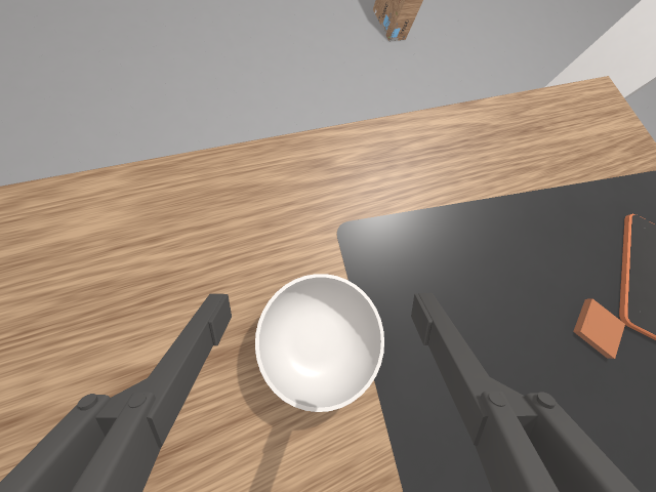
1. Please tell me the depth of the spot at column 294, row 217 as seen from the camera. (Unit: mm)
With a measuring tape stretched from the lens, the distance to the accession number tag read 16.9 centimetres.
291 millimetres
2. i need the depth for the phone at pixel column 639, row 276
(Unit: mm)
342 millimetres
